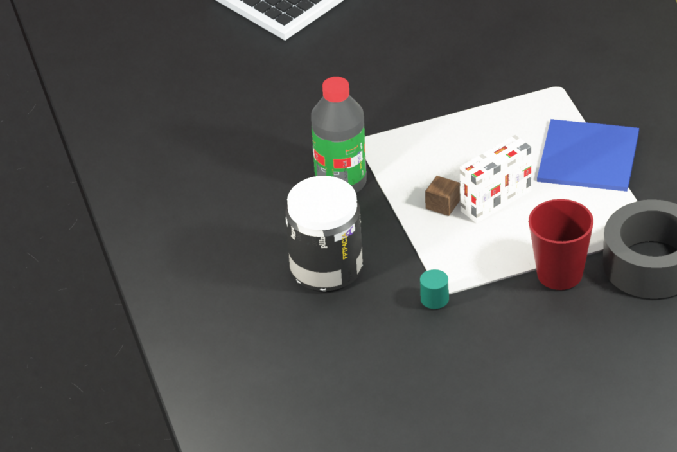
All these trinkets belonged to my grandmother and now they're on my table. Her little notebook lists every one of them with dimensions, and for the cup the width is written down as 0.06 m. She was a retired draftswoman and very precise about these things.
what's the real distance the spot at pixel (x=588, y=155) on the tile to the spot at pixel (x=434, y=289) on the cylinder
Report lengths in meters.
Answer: 0.29 m
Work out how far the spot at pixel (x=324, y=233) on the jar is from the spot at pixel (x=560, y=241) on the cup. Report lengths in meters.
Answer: 0.26 m
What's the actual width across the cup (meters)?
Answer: 0.06 m
